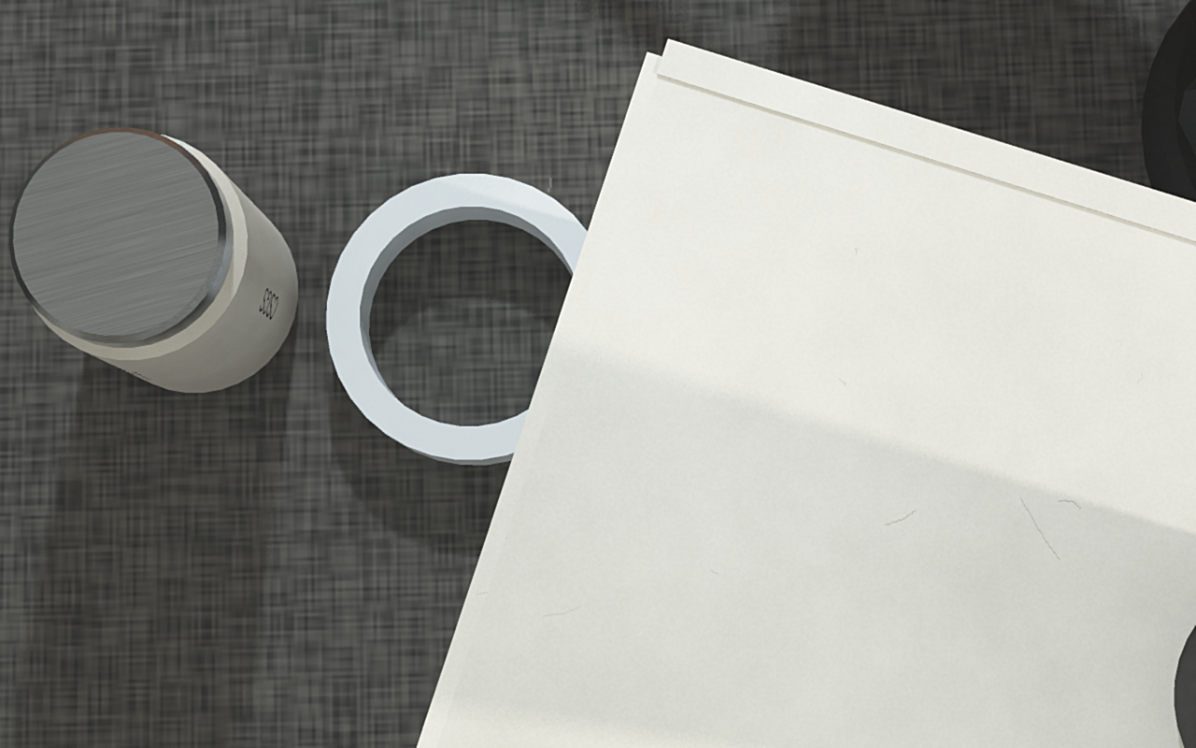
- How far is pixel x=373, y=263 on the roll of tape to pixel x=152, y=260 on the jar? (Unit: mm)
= 109
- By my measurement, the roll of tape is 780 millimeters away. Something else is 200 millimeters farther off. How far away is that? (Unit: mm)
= 980
